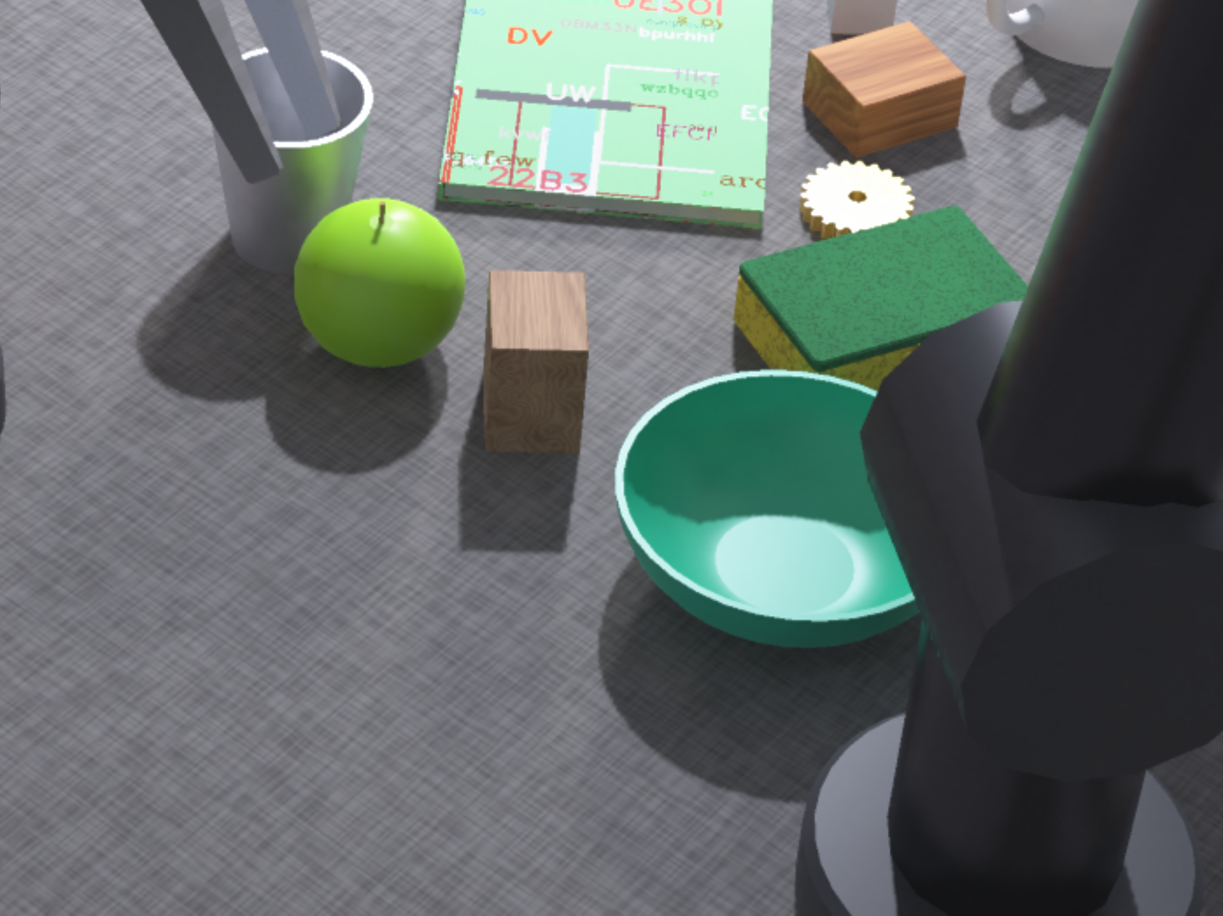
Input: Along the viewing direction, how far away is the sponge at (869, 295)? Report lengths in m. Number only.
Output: 1.51
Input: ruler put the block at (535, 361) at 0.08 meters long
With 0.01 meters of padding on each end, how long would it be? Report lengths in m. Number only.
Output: 0.1
